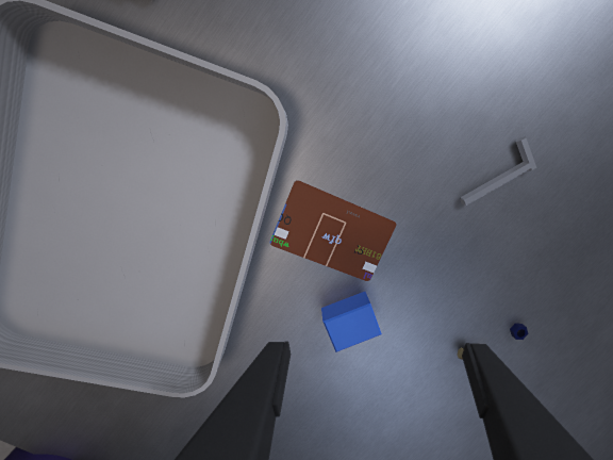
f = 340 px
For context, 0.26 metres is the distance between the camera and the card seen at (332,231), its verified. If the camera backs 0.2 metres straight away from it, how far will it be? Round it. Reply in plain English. It works out to 0.46 metres.
